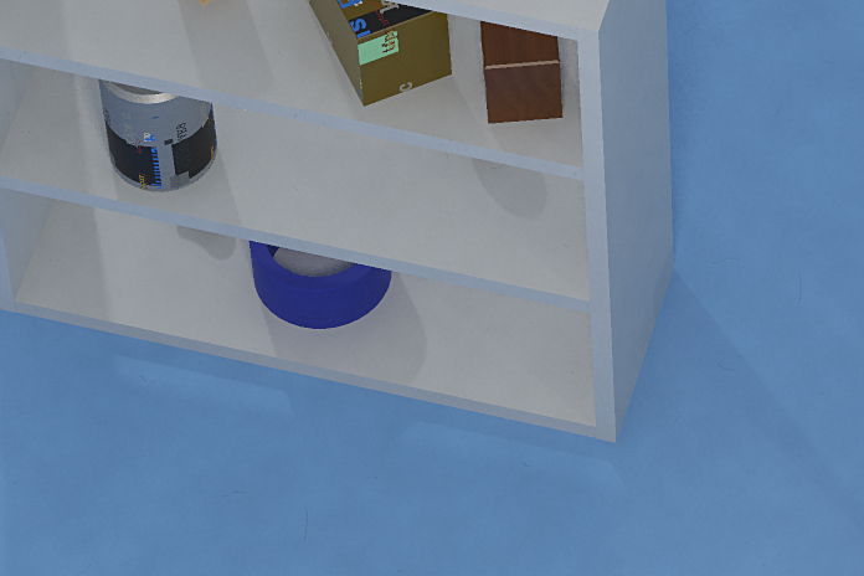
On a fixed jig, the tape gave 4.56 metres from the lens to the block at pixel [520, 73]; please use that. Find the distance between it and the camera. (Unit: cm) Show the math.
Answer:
Depth: about 456.0 cm, as given
So the depth is 456.0 cm.
